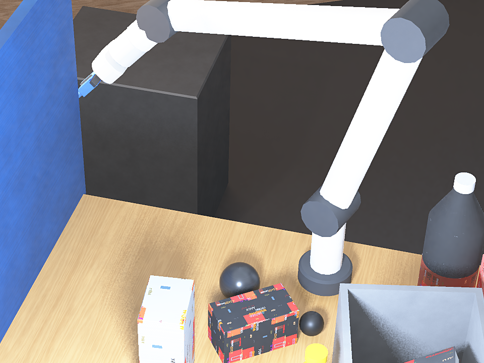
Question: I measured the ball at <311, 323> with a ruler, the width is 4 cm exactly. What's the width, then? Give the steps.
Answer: Real span = 4.0 cm (your figure)
Answer: 4.0 cm
